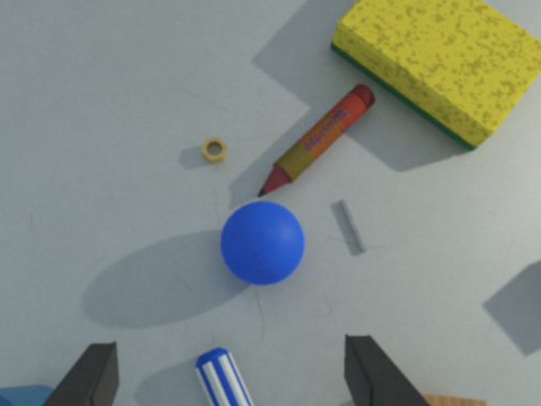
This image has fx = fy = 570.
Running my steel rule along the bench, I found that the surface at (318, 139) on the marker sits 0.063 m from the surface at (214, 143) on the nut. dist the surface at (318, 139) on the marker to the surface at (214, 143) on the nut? 0.063 m
